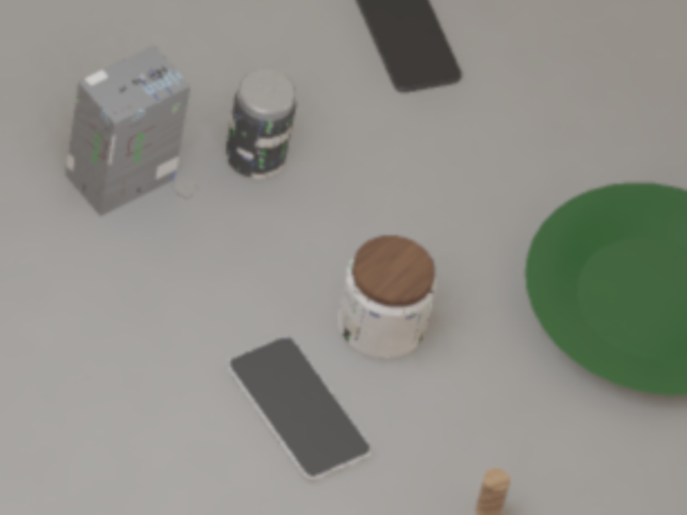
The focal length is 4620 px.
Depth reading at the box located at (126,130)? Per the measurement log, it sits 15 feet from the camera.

15 feet

